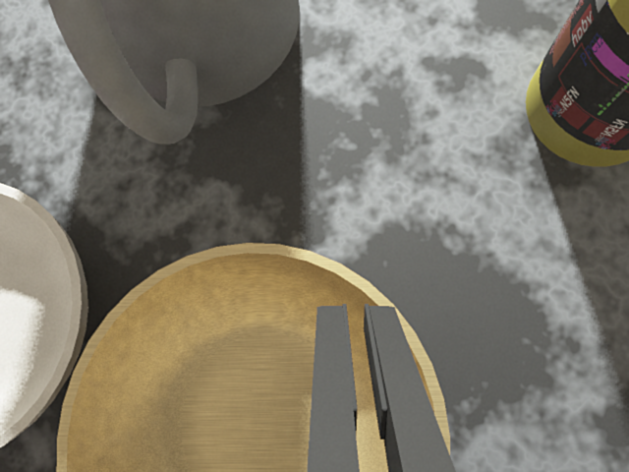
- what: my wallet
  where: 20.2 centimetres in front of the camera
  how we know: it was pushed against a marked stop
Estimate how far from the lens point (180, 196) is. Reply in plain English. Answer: Point (180, 196) is at a depth of 18.7 centimetres.
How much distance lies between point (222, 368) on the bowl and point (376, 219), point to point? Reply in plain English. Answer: Point (222, 368) on the bowl and point (376, 219) are 7.4 centimetres apart.
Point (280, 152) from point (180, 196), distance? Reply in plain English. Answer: In the real scene, point (280, 152) and point (180, 196) are separated by 4.1 centimetres, point to point.
